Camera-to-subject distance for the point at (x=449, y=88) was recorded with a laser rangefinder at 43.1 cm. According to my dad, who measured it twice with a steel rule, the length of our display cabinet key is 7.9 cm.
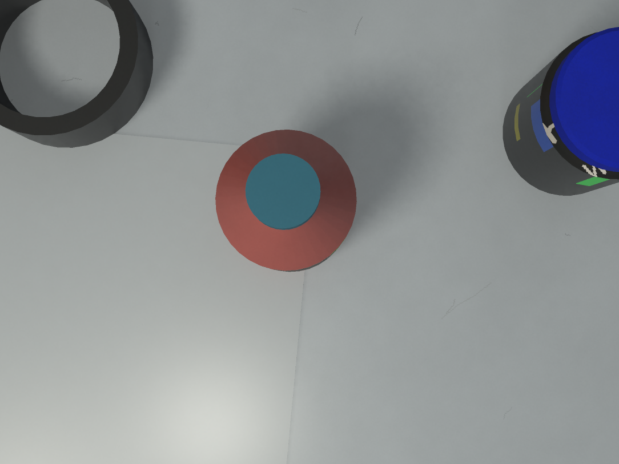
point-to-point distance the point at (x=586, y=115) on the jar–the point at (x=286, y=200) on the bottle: 10.8 cm
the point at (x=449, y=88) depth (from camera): 43.1 cm
